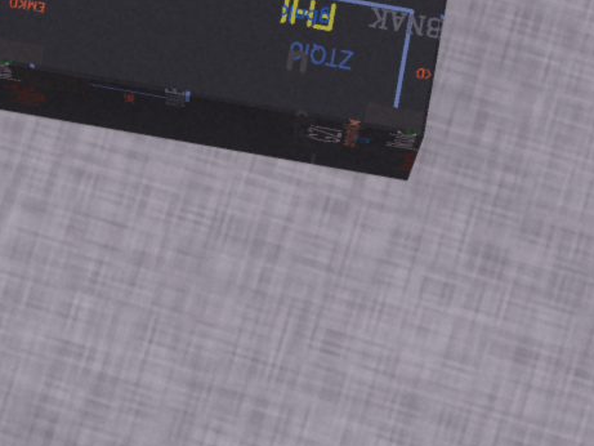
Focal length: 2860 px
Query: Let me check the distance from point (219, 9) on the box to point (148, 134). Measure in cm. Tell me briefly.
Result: Estimated: 5.5 centimetres.
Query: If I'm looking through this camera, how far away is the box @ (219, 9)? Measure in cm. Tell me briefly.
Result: About 61.7 centimetres.
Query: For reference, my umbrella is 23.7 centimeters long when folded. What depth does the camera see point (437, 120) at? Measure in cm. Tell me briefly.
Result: I'd estimate 66.8 centimetres.
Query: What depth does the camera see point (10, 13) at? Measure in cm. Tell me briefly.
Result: Around 61.6 centimetres.
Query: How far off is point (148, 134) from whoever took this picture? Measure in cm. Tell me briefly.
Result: Roughly 66.3 centimetres.
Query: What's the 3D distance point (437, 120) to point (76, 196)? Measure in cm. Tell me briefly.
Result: ~8.6 centimetres
